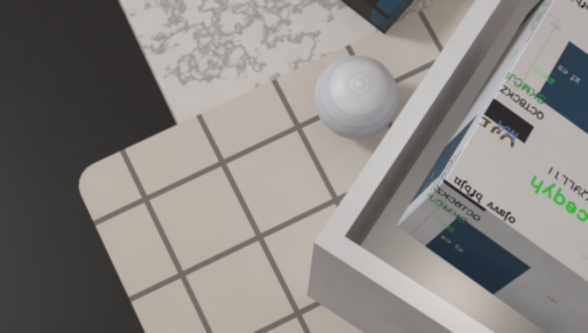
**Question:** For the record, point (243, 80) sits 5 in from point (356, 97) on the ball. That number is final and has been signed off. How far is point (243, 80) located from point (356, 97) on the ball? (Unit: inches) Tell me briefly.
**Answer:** Straight line: 5 in.

